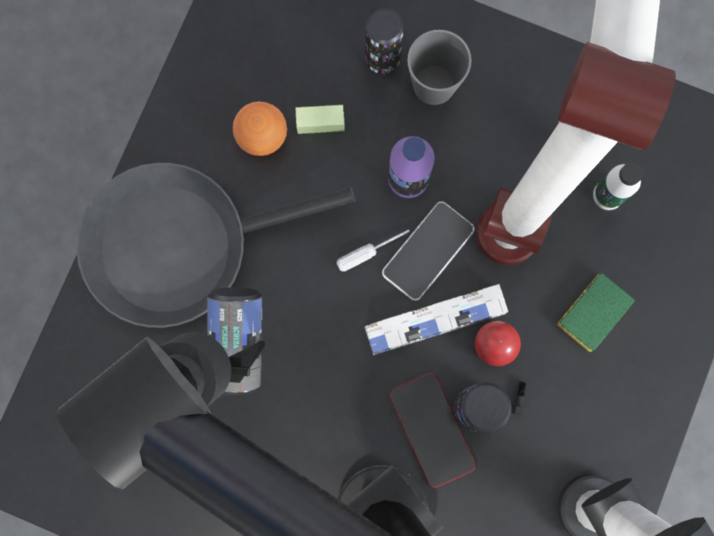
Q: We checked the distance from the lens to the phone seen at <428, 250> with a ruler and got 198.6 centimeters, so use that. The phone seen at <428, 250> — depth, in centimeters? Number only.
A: 198.6
